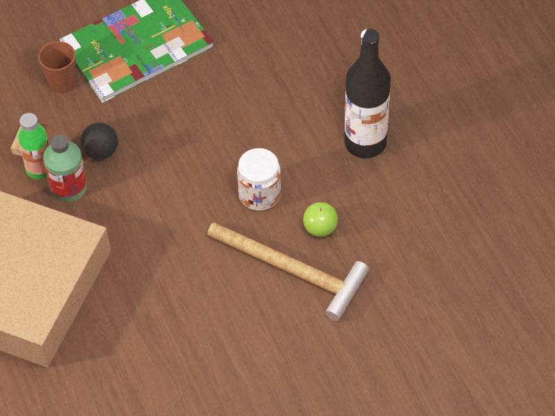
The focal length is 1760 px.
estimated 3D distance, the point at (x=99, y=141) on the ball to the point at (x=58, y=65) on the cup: 0.22 m
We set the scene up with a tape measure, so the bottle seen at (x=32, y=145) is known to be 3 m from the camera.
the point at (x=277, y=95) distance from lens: 3.18 m
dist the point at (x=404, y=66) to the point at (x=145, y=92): 0.48 m
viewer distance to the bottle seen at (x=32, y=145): 3 m
